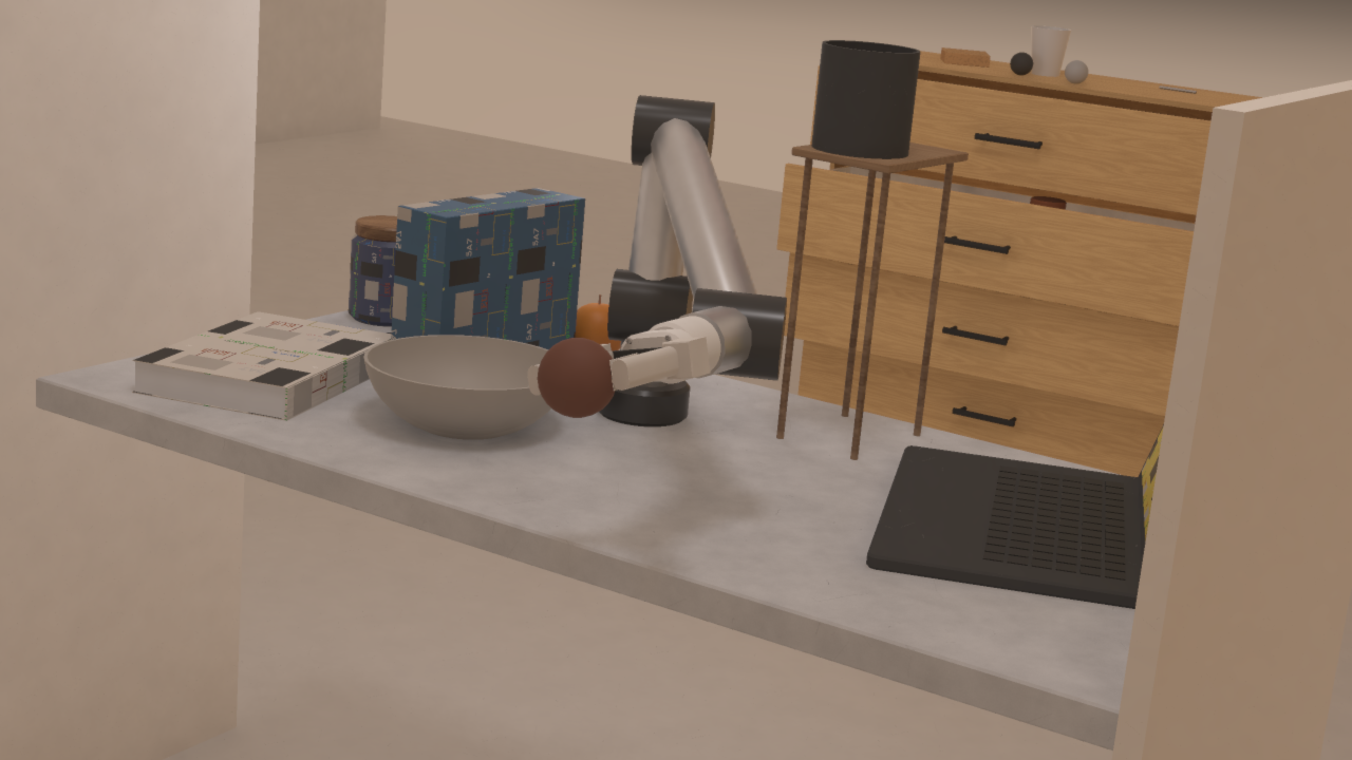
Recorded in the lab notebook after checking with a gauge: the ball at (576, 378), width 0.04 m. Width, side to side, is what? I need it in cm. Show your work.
Physical size = 4.0 cm (your figure)
Answer: 4.0 cm
